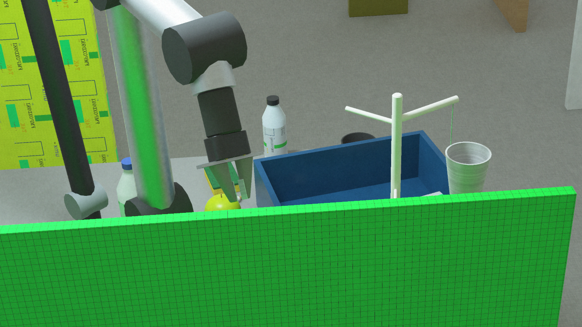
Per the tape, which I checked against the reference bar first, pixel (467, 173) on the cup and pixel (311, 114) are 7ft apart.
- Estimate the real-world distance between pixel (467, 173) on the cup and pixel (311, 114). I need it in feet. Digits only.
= 7
